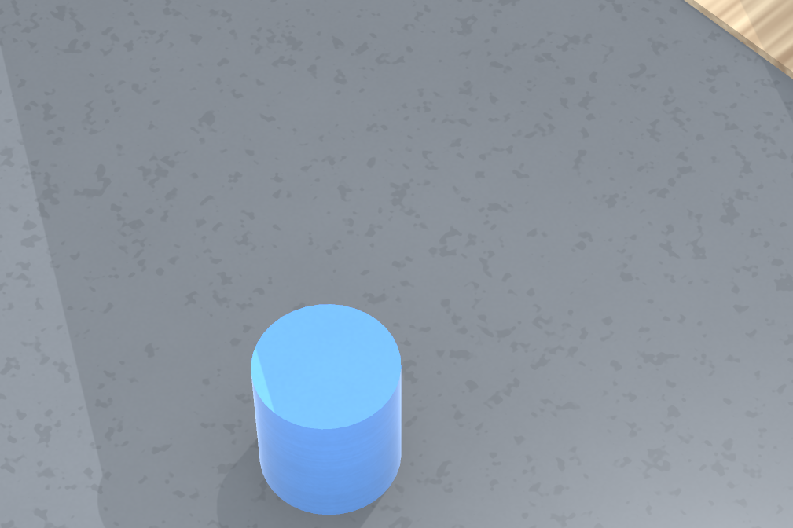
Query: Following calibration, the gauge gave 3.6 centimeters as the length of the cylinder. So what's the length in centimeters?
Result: 3.6 centimeters
